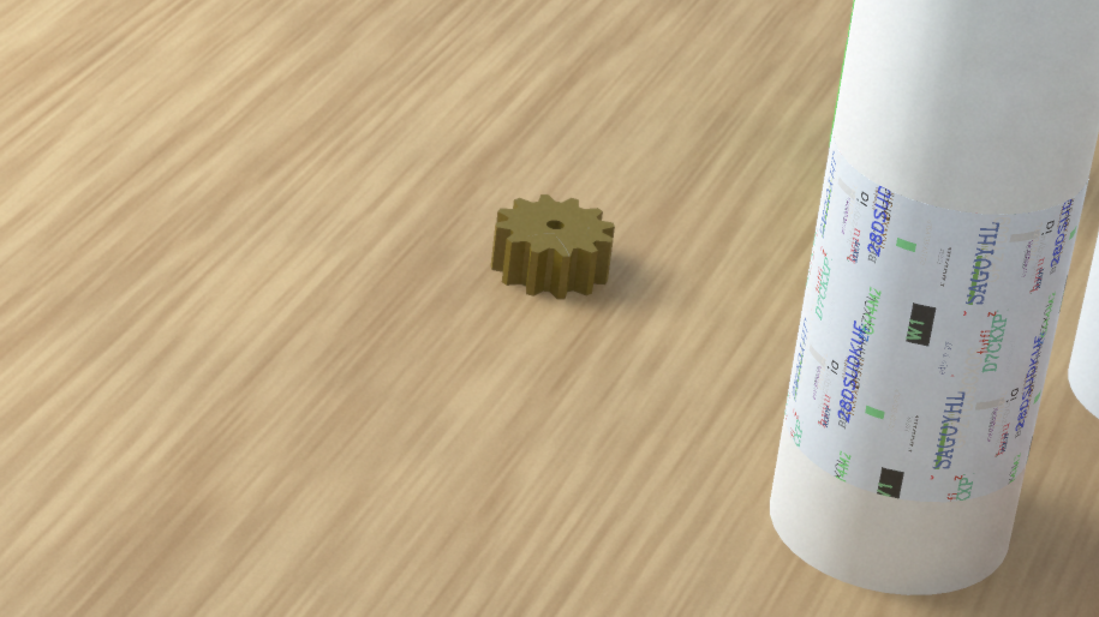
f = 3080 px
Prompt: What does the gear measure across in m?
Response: 0.05

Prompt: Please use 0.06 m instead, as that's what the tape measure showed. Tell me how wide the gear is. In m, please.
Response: 0.06

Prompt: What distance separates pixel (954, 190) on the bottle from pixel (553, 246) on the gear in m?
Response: 0.34

